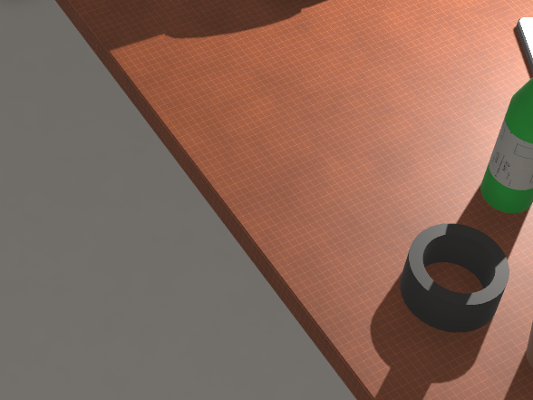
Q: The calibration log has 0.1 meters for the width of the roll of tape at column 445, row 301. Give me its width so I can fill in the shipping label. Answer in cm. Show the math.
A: Physical span = 10.0 cm (as stated)
There's nothing to calculate: the width is 10.0 cm.
